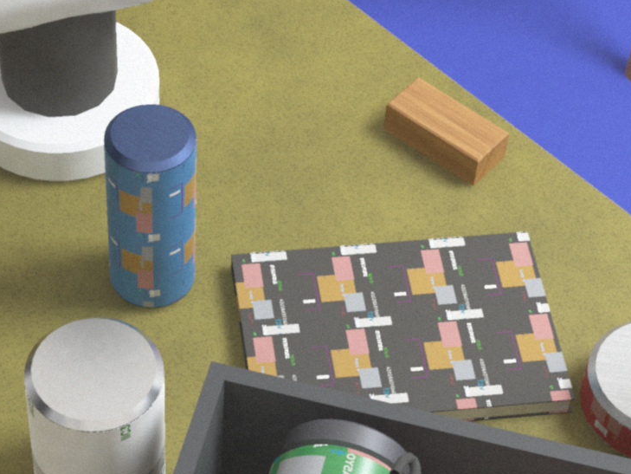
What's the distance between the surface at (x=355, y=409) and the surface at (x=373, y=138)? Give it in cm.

32.5

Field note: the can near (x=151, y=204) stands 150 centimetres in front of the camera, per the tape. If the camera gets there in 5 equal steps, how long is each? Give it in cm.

30

